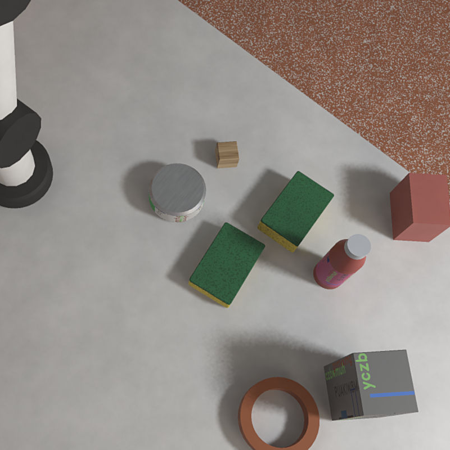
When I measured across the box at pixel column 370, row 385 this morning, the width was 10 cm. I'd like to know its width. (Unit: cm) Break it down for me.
Real size ≈ 10.0 cm (your figure)
No estimate is needed, so the answer is 10.0 cm.
